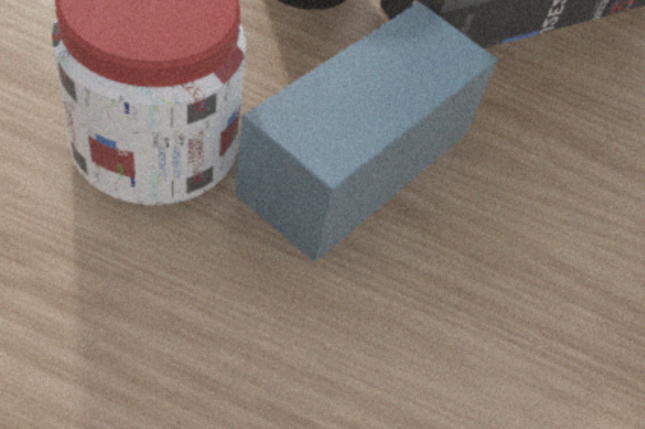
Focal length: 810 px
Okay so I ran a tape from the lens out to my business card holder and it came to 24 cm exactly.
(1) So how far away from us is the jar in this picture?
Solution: 31.5 cm
